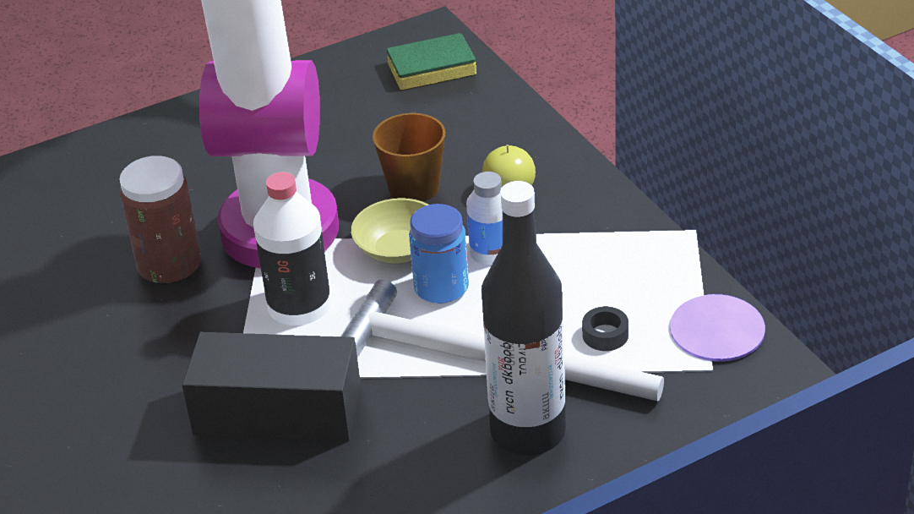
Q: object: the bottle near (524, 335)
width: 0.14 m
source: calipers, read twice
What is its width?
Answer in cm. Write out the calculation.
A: True size = 14.0 cm (your figure)
There's nothing to calculate: the width is 14.0 cm.
